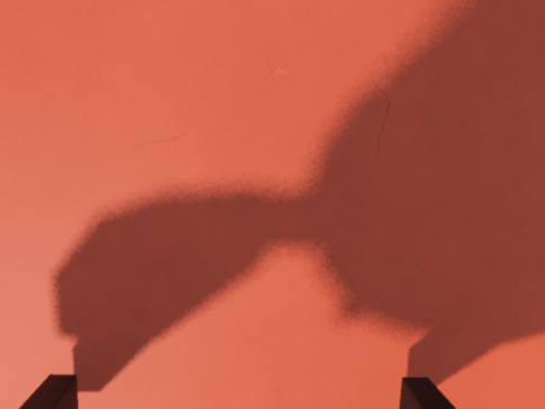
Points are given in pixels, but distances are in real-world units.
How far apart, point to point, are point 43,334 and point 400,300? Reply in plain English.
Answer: I'd say 8.1 centimeters.
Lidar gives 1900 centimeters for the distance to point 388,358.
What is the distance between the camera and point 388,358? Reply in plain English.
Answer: About 10.1 centimeters, going by the photo. Is 1900 centimeters a typo?
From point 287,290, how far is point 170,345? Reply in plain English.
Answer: It comes to 3 centimeters.
